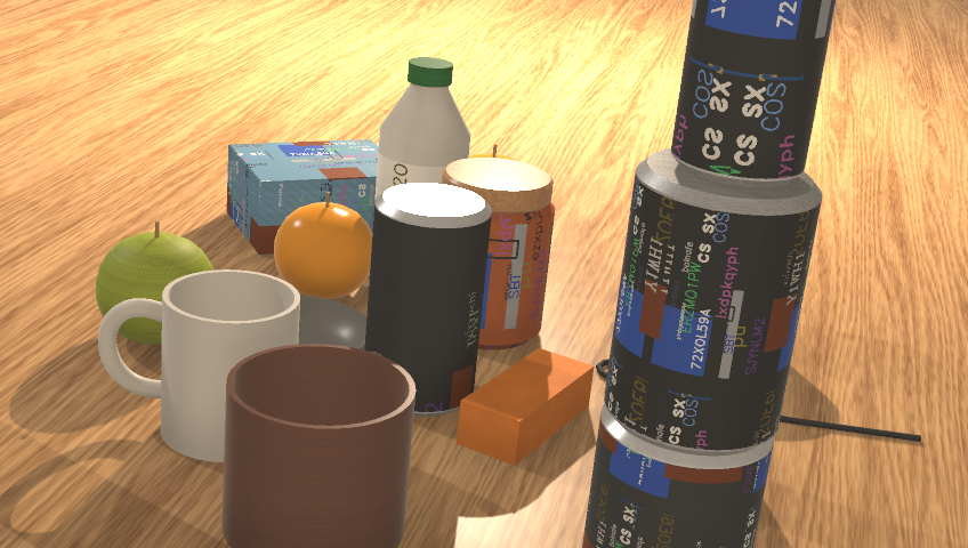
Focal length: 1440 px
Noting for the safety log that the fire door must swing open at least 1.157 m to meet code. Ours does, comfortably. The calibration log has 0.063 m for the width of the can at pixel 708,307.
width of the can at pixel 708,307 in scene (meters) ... 0.063
